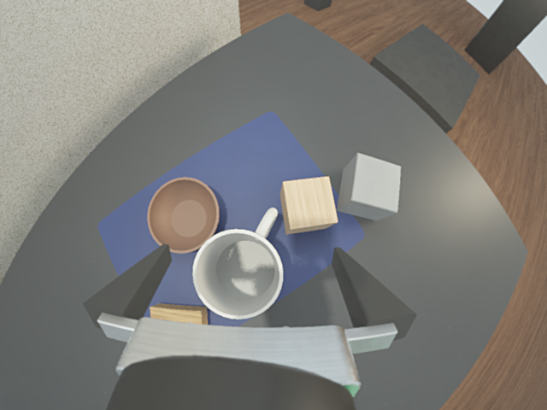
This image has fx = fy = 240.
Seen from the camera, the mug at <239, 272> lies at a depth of 29.9 cm.
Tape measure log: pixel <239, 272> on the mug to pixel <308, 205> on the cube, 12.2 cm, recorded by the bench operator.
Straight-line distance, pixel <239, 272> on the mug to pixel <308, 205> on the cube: 12.2 cm.
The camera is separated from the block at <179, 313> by 26 cm.
